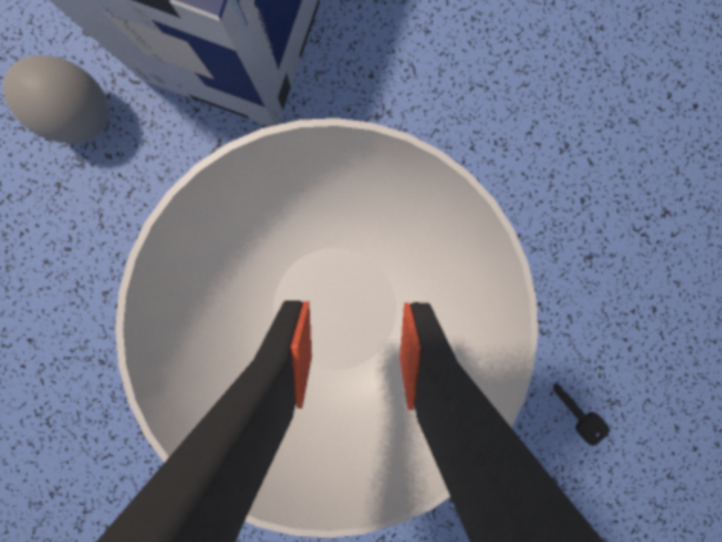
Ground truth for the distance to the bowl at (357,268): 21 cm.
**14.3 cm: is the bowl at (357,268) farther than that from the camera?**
Yes

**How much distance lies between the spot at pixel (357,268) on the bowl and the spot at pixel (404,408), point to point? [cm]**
8.4

